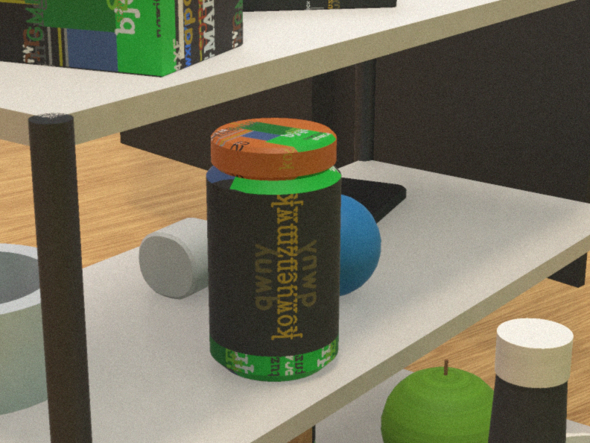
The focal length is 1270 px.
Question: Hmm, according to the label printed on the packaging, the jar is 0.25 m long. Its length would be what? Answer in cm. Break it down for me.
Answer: Real span = 25.0 cm (your figure)
Answer: 25.0 cm
